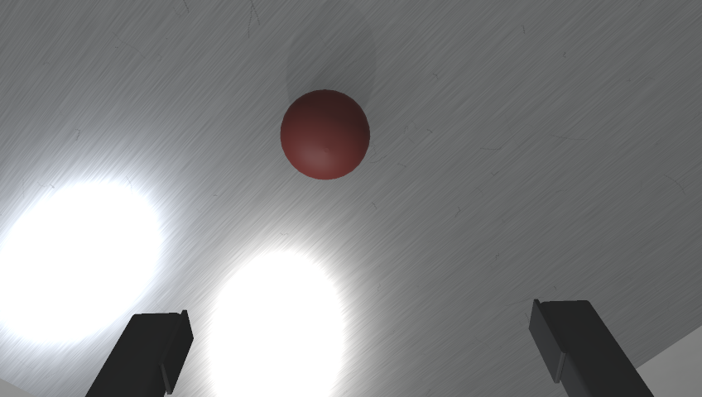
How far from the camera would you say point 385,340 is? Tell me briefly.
It's 293 mm away.
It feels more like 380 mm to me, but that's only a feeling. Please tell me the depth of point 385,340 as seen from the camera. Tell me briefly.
The camera is 293 mm from point 385,340.
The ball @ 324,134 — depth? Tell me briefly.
Roughly 194 mm from the viewpoint.
